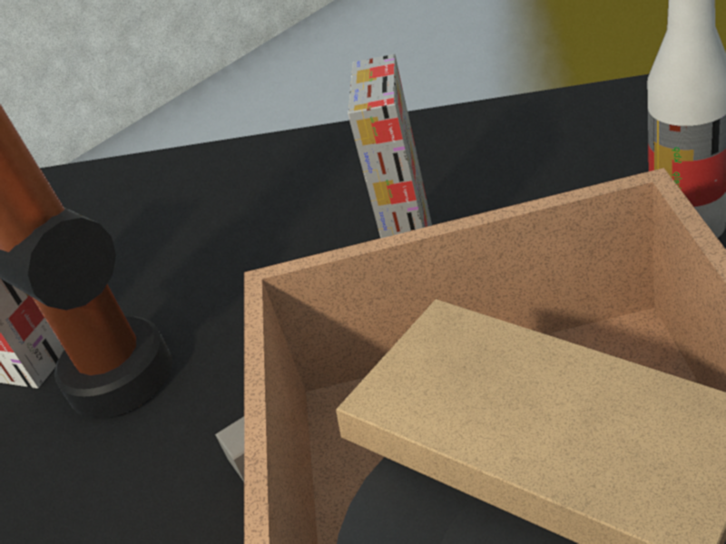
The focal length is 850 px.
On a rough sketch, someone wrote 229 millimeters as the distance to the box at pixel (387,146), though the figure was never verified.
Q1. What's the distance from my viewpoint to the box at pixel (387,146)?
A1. 645 millimeters

